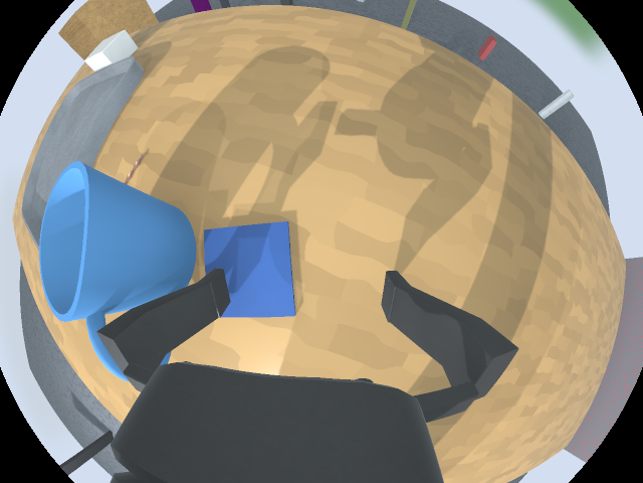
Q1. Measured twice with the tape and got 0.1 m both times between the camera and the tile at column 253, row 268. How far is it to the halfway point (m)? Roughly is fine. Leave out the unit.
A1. 0.05

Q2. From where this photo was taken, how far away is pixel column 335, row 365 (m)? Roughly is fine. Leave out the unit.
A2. 0.1

